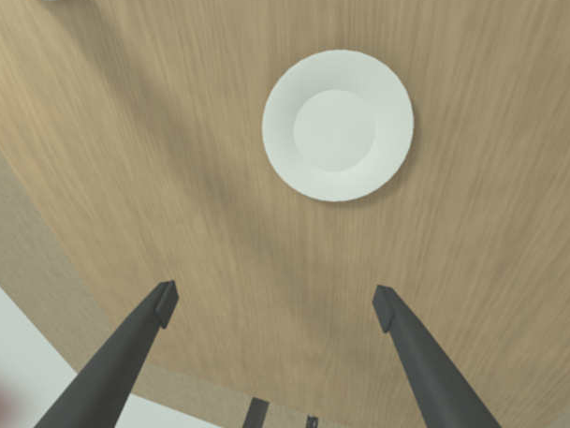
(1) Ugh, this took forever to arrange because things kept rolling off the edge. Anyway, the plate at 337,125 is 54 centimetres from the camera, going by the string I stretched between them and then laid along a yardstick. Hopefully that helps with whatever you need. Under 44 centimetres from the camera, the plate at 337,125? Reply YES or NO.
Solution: NO
